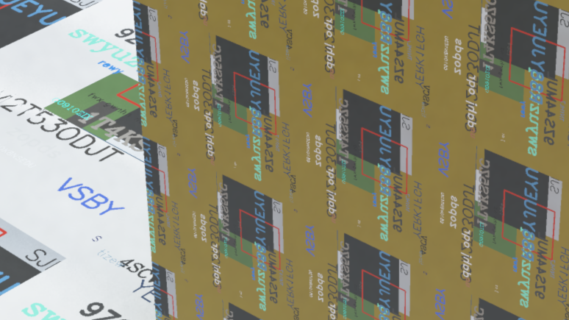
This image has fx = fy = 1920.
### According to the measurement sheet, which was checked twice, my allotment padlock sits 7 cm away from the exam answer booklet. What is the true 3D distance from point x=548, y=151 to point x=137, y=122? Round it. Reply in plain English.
~39 cm

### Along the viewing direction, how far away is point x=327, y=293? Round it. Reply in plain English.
67 cm, roughly.

